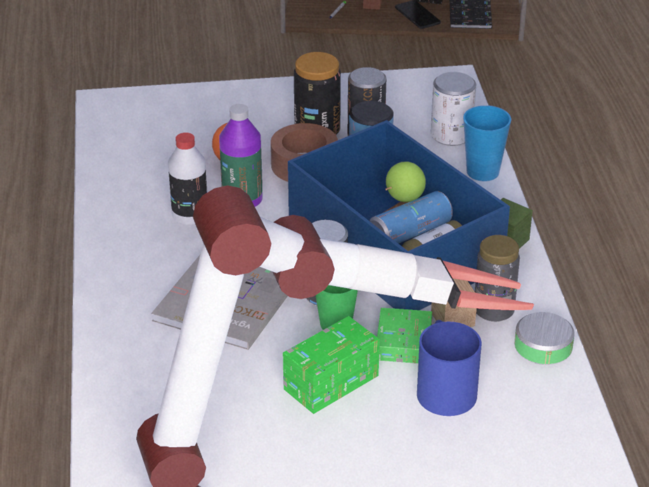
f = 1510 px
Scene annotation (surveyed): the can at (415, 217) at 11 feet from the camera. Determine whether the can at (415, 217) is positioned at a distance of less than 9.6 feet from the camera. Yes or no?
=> No
